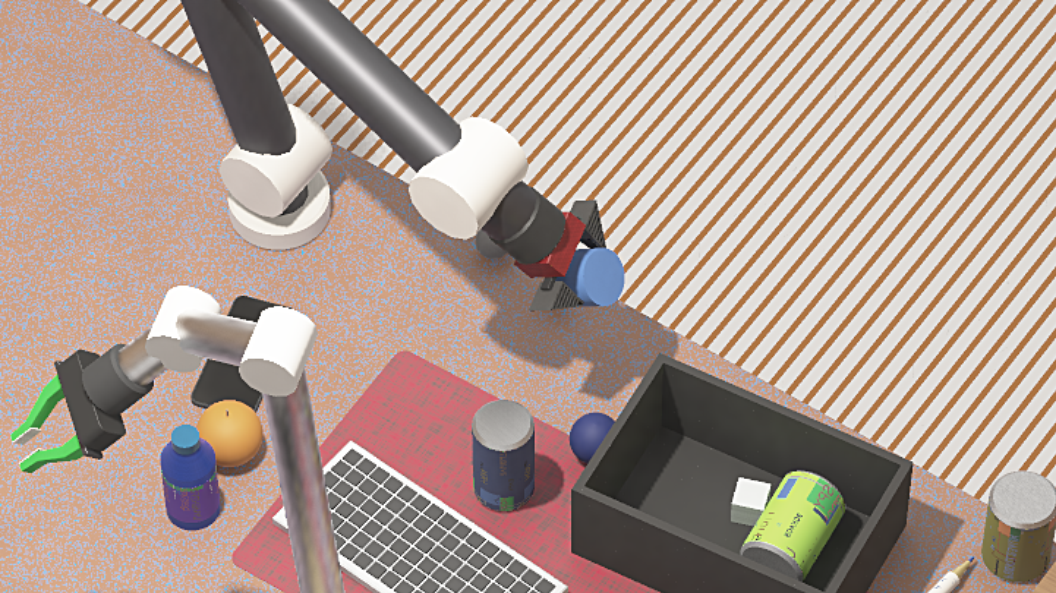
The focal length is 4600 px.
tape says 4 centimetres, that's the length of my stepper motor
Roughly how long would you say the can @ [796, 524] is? Approximately 11 centimetres.
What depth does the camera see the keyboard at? Approximately 488 centimetres.
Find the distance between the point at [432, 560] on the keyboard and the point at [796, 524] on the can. Approximately 39 centimetres.
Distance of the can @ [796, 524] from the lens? Approximately 483 centimetres.
